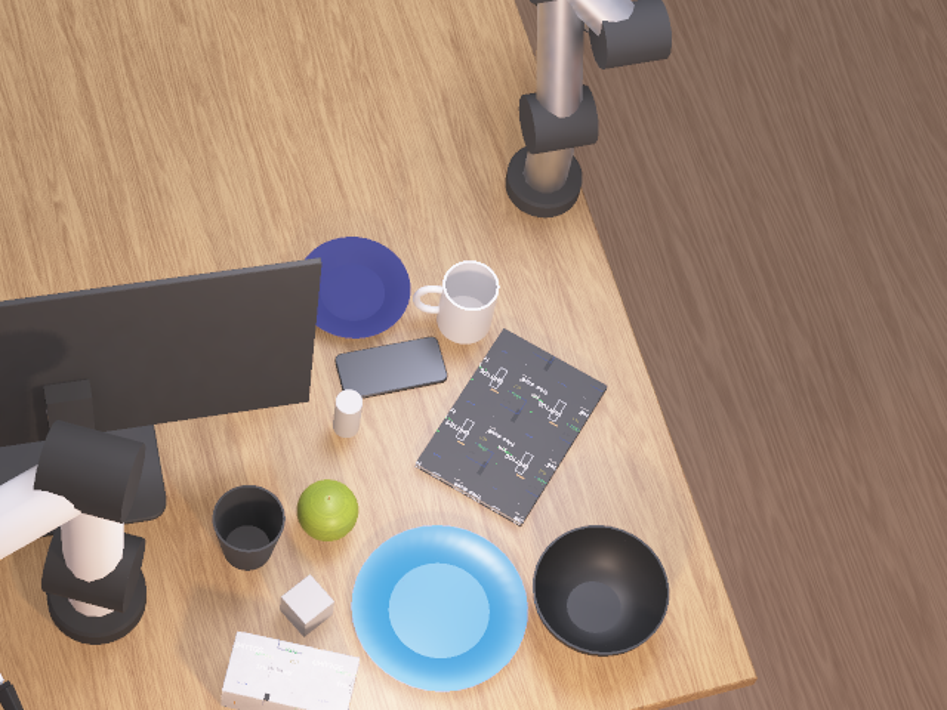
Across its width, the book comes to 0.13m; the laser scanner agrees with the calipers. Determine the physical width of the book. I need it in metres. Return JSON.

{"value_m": 0.13}

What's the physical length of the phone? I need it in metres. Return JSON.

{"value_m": 0.12}

